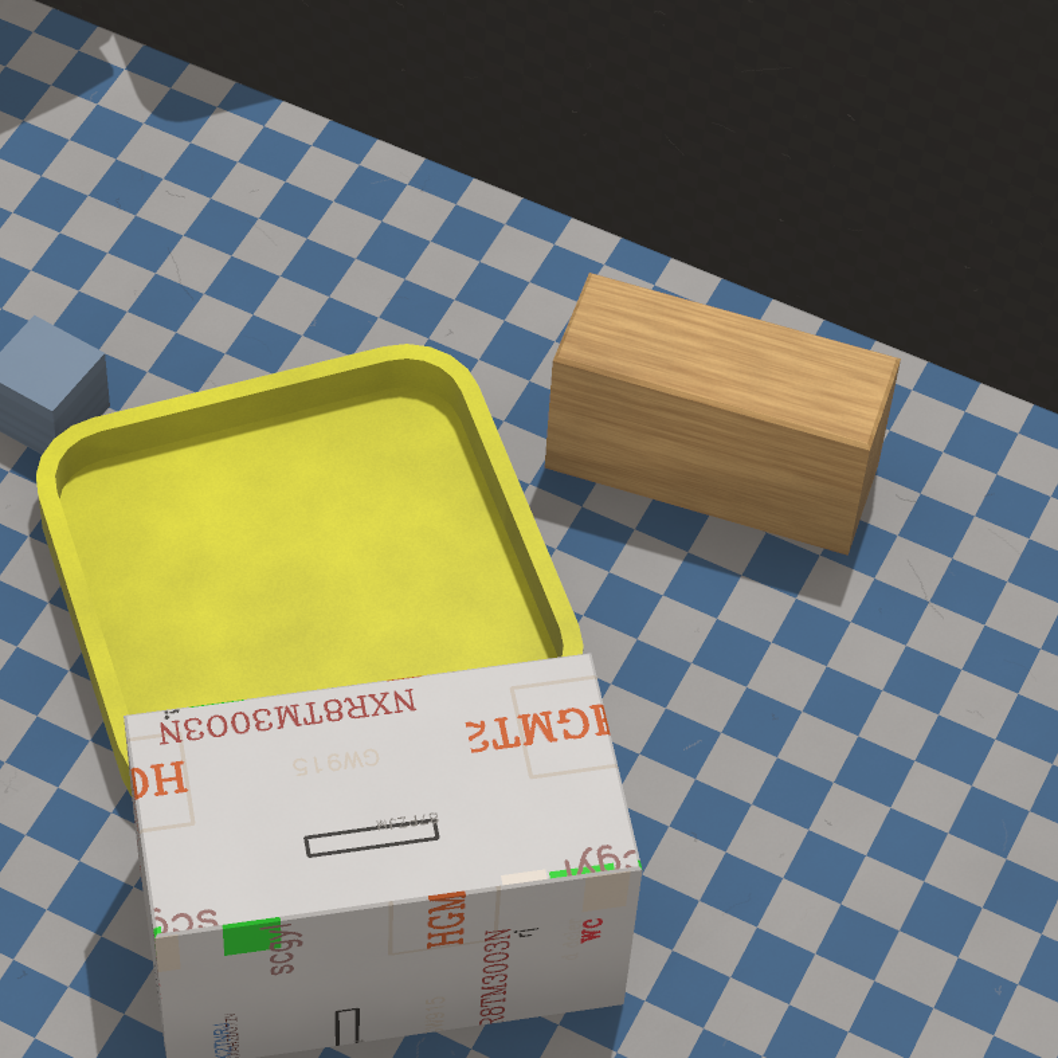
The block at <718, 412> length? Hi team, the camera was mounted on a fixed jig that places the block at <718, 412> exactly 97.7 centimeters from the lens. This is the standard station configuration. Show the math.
Depth = 97.7 cm (as stated)
Edges: (551, 364), (878, 458)
Size in pixels = √((878 - 551)² + (458 - 364)²) = 340 px
Focal length ≈ 3410 px
True size = depth · size in pixels / focal length = 97.7 · 340 / 3410 = 9.7 cm
